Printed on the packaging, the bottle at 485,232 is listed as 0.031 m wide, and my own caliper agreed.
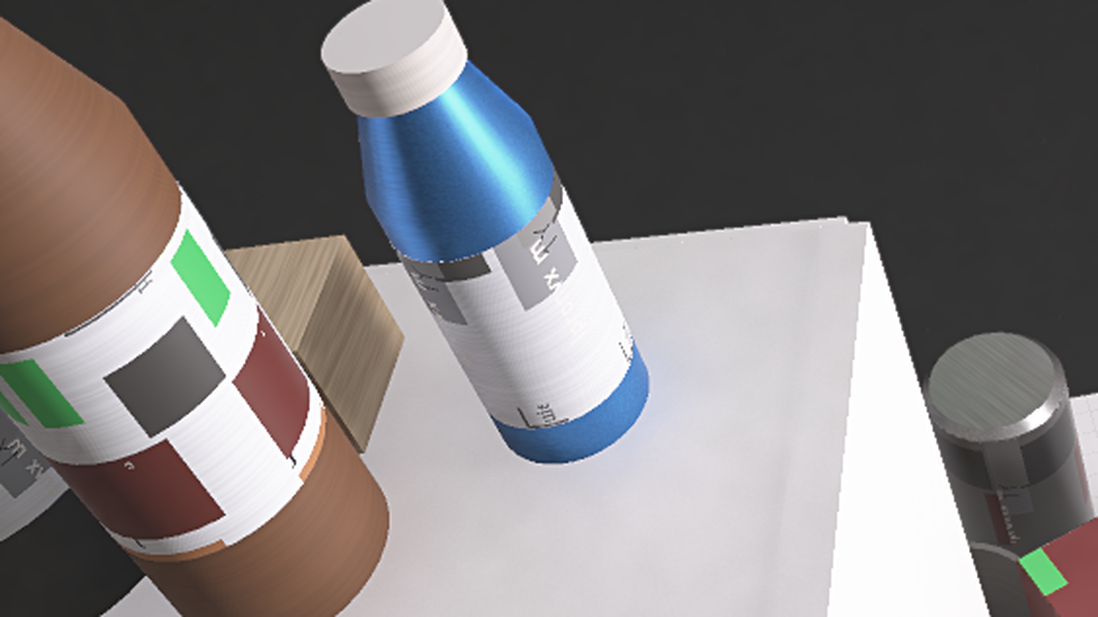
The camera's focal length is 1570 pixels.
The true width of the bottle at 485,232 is 0.031 m.
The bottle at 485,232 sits 0.266 m from the camera.
